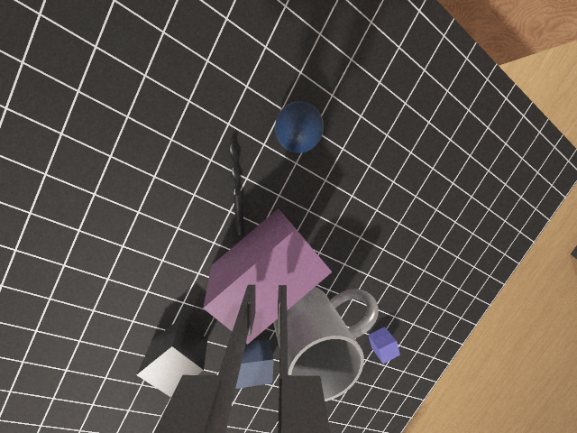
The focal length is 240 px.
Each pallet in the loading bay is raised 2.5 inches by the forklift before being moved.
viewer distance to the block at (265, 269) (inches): 6.7
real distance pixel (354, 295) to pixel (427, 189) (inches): 5.6
